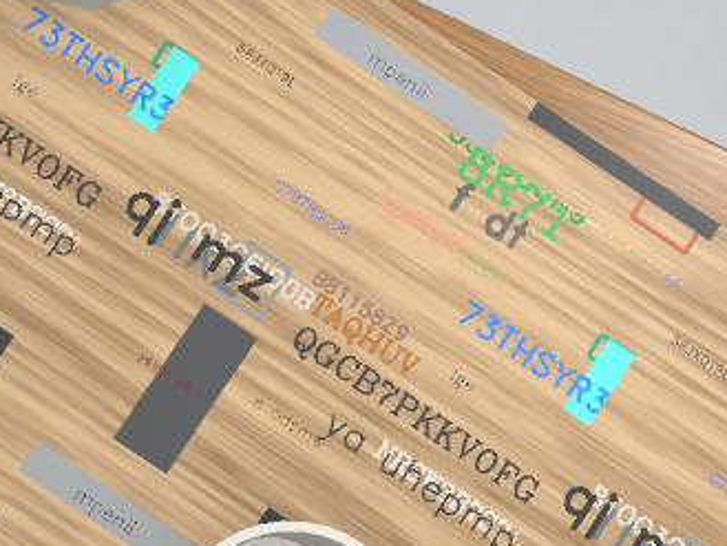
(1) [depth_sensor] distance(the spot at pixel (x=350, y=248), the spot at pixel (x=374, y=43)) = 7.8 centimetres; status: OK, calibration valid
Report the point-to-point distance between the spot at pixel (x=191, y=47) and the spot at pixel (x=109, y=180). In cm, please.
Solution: 5.8
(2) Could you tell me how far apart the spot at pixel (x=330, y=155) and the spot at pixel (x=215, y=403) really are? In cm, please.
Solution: 10.2
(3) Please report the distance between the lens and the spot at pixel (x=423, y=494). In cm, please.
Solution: 46.1
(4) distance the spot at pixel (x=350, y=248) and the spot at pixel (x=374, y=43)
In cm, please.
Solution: 7.8
